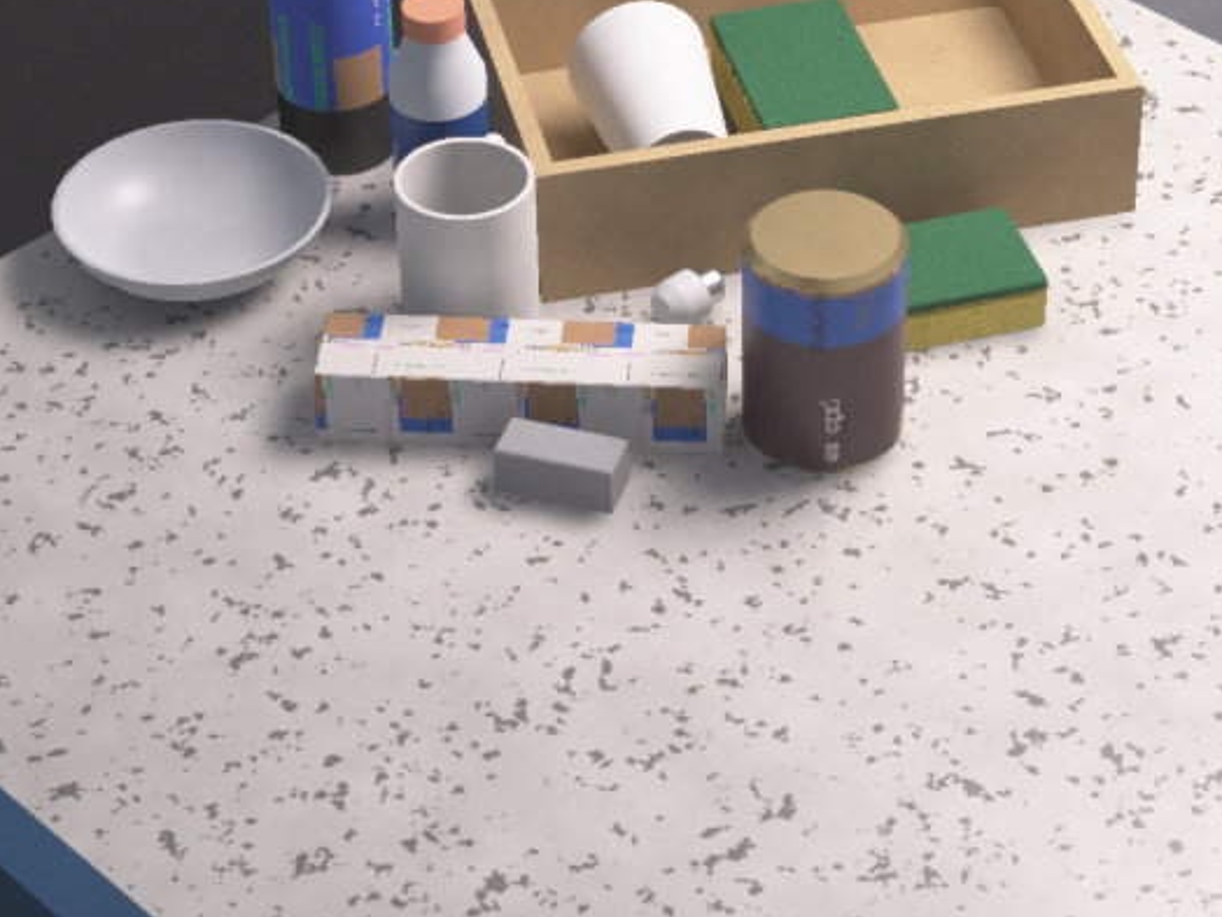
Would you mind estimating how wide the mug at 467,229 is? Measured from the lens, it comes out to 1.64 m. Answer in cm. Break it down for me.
Distance from the camera ≈ 164.0 cm (your figure)
Edges: (398, 230), (536, 225)
Size in the image = √((536 - 398)² + (230 - 225)²) = 138 px
Focal length ≈ 3840 px
True size = distance from the camera × size in the image / focal length = 164.0 × 138 / 3840 = 5.9 cm
